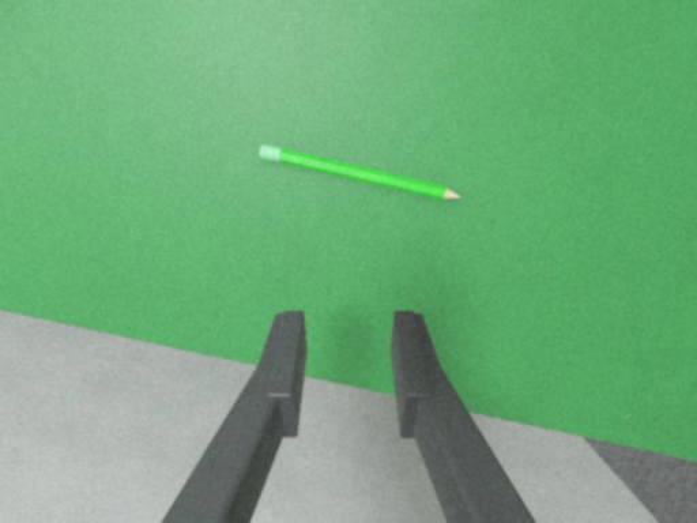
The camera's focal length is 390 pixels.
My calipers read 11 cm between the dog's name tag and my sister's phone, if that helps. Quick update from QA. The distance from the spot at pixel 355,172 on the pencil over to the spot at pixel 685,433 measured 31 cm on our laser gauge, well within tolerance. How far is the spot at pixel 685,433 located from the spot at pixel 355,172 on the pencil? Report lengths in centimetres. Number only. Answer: 31
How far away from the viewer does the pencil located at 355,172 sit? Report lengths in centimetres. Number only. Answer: 23.5
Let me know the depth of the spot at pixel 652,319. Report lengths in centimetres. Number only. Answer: 27
